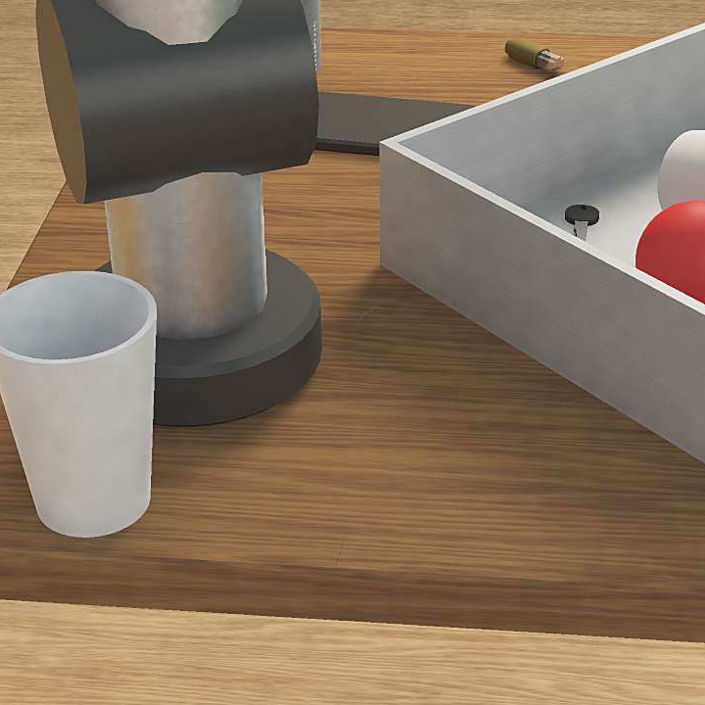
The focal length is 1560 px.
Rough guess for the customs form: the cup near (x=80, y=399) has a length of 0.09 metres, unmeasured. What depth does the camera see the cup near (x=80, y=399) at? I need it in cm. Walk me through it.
Actual span: about 11.4 cm
Endpoints: (68, 271), (68, 535)
Span in the image = 535 - 271 = 264 px
Distance from the camera = focal length * actual span / span in the image = 1560 * 11.4 / 264 = 67.4 cm
